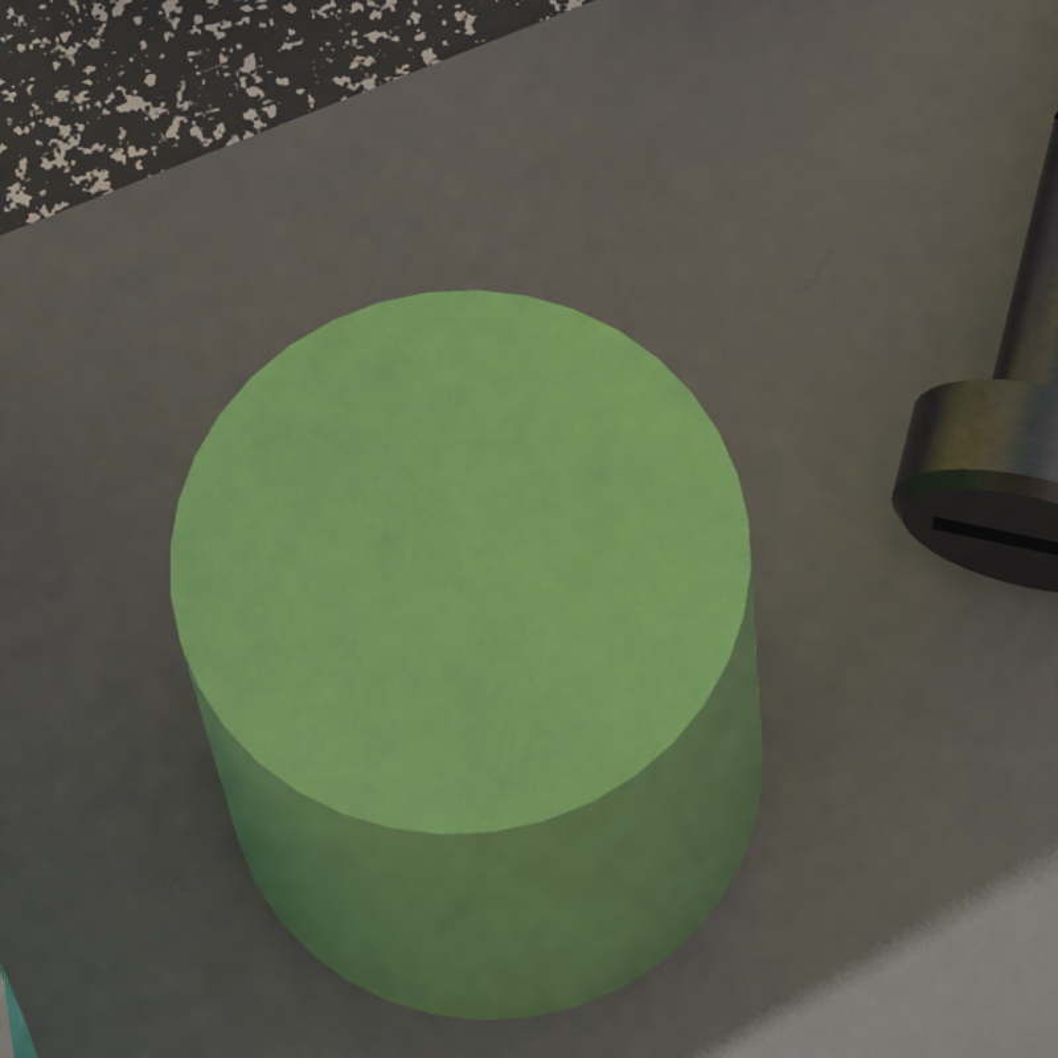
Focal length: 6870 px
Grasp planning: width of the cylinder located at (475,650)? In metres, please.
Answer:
about 0.056 m
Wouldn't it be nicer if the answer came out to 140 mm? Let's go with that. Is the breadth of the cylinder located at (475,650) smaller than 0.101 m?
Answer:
yes
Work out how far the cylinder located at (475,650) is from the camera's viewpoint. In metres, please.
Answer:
about 0.673 m
